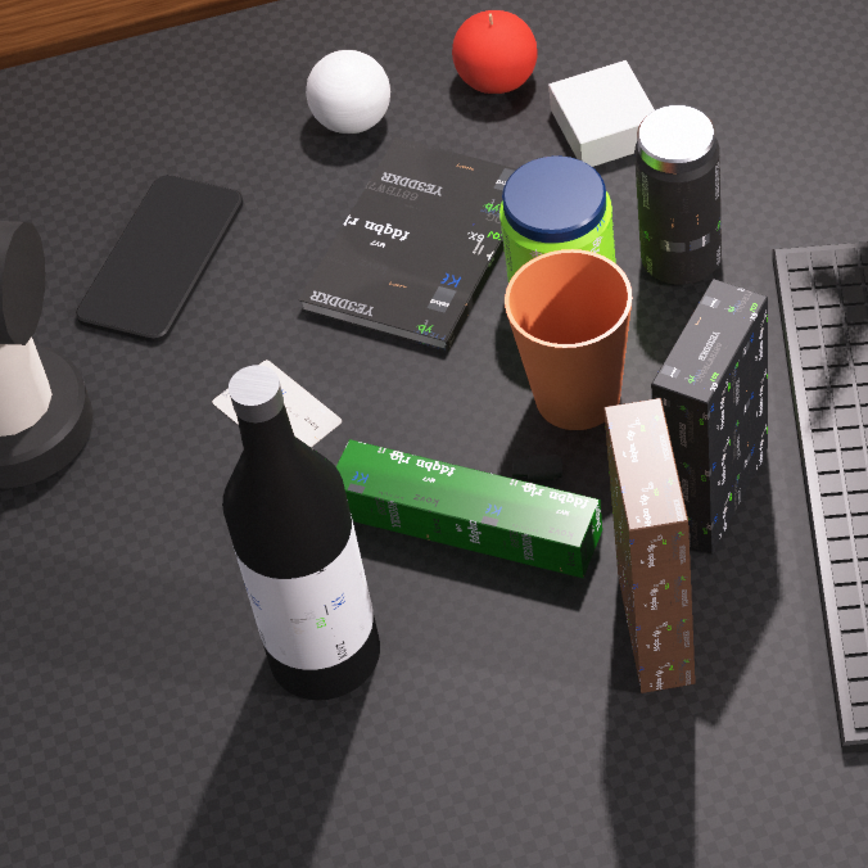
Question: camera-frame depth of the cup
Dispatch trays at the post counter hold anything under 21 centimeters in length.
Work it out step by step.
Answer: Physical size ≈ 7.8 cm
Edges: (515, 339), (627, 339)
Apparent size = 627 - 515 = 112 px
Focal length ≈ 2480 px
Distance = focal length × physical size / apparent size = 2480 × 7.8 / 112 = 172.7 cm
